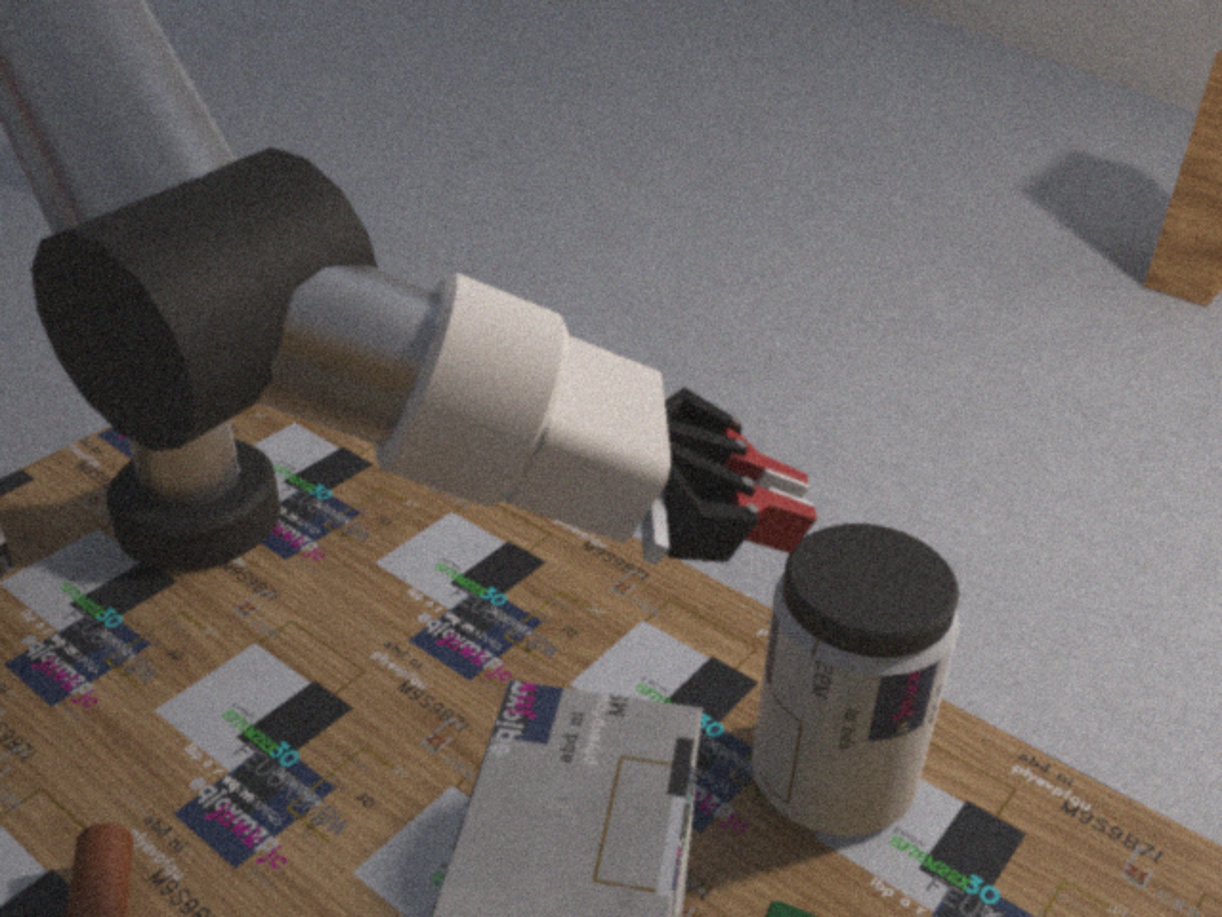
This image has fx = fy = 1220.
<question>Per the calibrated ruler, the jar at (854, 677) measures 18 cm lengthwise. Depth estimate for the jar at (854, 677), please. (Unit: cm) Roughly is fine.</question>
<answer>Approximately 63 cm.</answer>
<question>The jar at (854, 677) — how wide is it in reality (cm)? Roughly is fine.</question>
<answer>Approximately 10 cm.</answer>
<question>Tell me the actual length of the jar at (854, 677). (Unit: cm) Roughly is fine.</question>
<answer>18 cm.</answer>
